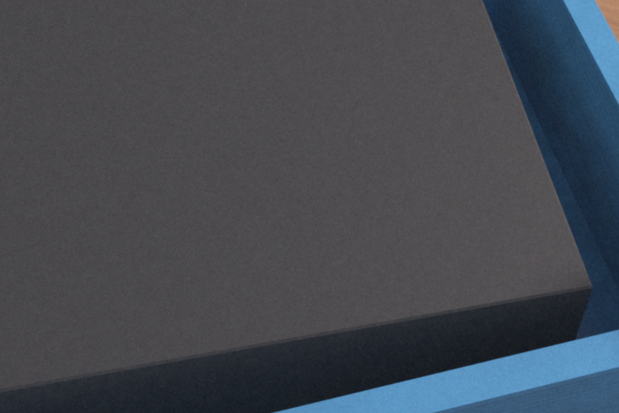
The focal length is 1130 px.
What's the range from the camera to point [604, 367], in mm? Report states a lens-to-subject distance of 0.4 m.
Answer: 400 millimeters.
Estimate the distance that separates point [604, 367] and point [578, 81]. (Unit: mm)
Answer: I get 158 millimeters.
